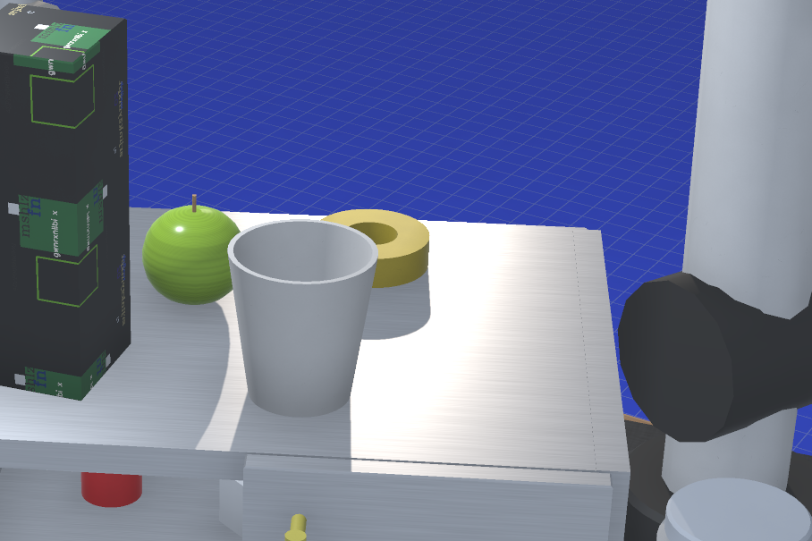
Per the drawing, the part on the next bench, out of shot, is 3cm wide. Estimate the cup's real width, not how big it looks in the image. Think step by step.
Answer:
Distance from the camera ≈ 120.6 cm
Endpoints: (239, 326), (366, 308)
Span in the image = √((366 - 239)² + (326 - 308)²) = 128 px
Focal length ≈ 2320 px
Physical span = distance from the camera × span in the image / focal length = 120.6 × 128 / 2320 = 6.7 cm
